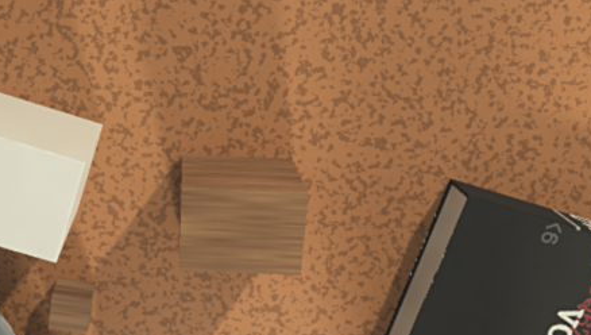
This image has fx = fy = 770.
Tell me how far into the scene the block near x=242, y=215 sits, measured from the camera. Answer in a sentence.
It's 351mm away.
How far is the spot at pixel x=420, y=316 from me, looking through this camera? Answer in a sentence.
I'd say 409mm.
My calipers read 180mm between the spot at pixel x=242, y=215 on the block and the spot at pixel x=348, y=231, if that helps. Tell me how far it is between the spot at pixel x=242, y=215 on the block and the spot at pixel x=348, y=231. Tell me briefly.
180mm
